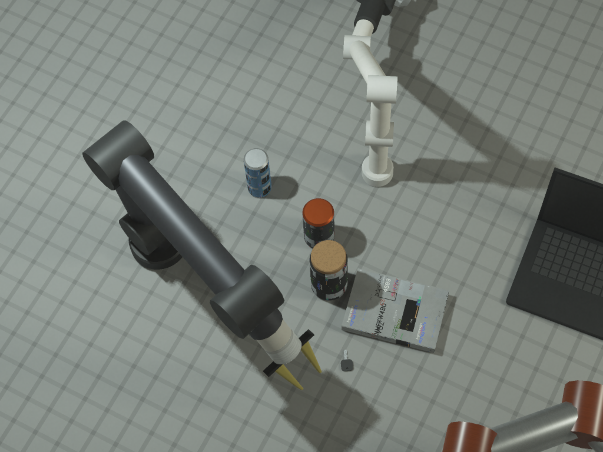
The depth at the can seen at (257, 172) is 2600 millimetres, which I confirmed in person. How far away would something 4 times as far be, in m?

10.4m

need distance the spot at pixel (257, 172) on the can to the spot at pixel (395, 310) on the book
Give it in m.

0.41m

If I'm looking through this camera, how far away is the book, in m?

2.56m

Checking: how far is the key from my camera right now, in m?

2.53m

